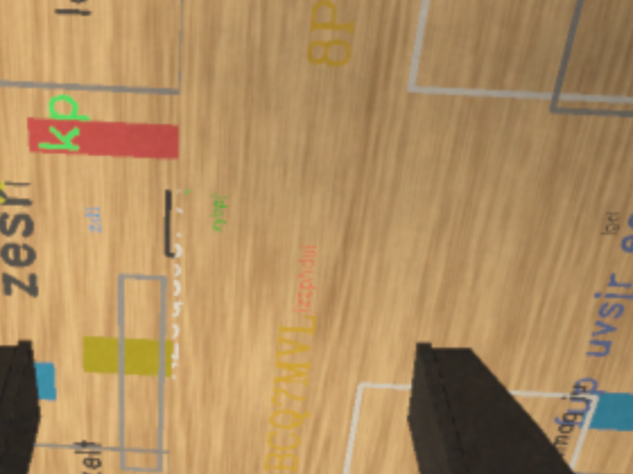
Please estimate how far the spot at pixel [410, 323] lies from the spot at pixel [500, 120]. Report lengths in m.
approx. 0.059 metres

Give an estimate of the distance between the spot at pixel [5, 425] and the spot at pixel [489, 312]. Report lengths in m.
approx. 0.146 metres

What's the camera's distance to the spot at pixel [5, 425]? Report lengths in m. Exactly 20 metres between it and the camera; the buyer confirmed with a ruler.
I think there's been a mix-up: it looks like 0.131 metres, not 20 metres.

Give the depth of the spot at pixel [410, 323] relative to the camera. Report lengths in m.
approx. 0.252 metres

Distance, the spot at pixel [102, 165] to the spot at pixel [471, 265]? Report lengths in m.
approx. 0.09 metres

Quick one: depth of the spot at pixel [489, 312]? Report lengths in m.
approx. 0.251 metres

